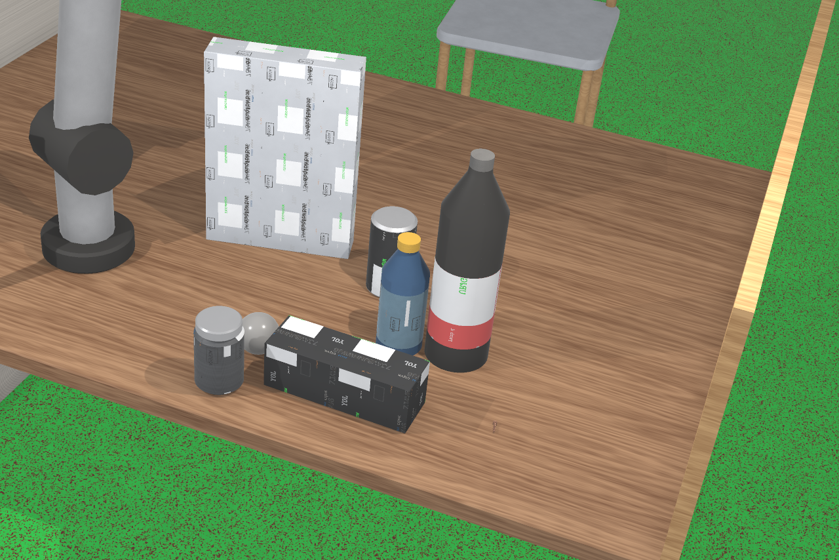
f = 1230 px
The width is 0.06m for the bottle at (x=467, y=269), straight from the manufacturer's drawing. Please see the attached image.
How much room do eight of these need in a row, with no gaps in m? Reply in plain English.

That would be 0.48m.

